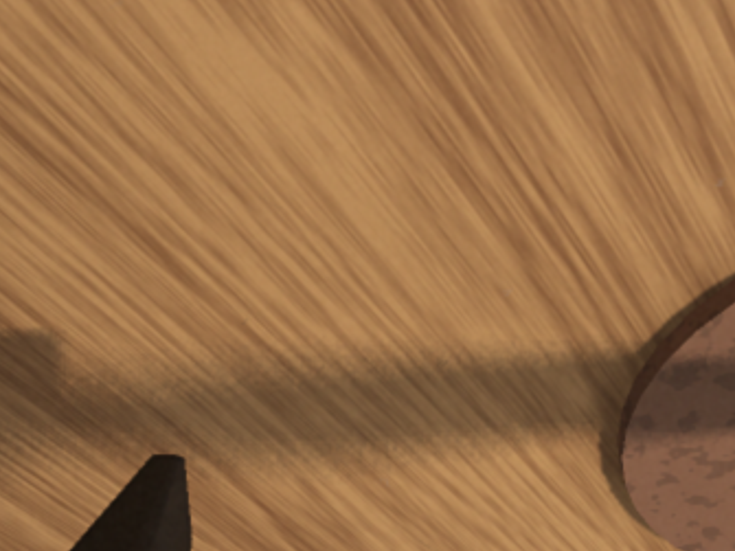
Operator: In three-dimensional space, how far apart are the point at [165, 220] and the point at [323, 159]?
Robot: 0.026 meters
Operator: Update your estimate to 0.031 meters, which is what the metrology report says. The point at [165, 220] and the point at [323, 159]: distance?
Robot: 0.031 meters
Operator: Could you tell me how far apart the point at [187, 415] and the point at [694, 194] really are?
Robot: 0.109 meters
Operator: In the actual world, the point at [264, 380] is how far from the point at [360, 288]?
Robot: 0.032 meters
